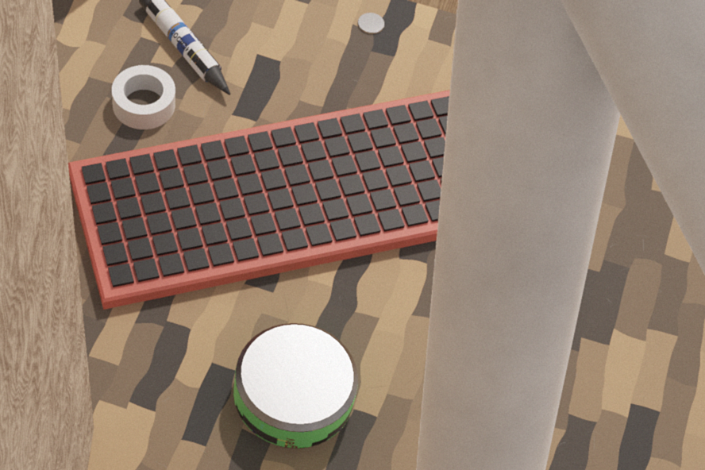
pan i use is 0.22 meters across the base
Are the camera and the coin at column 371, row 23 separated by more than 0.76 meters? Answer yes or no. Yes.
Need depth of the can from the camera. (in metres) Around 0.936 meters.
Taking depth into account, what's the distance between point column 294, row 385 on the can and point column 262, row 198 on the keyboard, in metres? Around 0.171 meters.
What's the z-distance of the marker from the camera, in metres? Around 1.116 meters.
